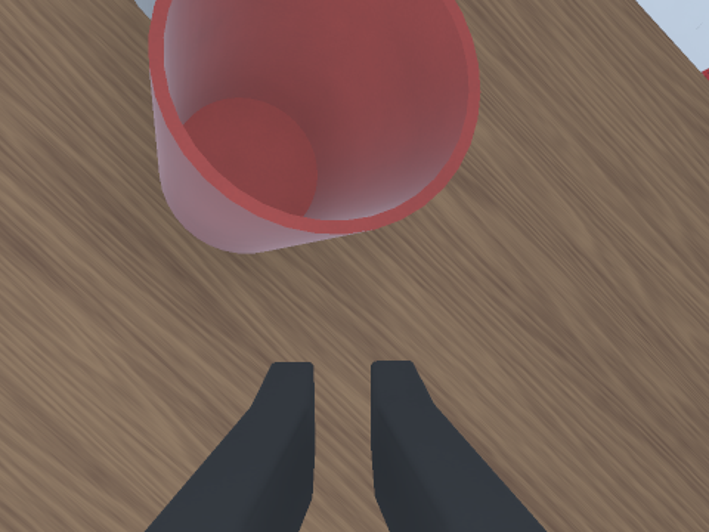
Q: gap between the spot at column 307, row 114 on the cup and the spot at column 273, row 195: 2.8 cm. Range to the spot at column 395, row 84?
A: The depth is 22.8 cm.
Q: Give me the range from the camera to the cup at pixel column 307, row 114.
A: 27.1 cm.
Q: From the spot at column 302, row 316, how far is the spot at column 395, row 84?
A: Straight line: 8.4 cm.
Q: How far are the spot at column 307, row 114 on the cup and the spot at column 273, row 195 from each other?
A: It's 2.8 cm, as stated.
